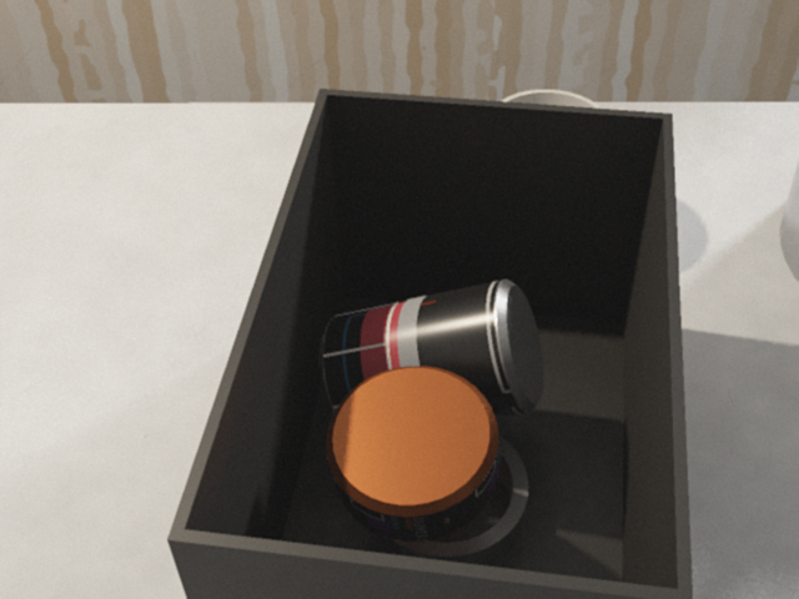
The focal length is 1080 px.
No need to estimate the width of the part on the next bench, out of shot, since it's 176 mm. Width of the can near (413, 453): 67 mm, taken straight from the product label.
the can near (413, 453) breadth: 67 mm
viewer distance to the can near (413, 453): 423 mm
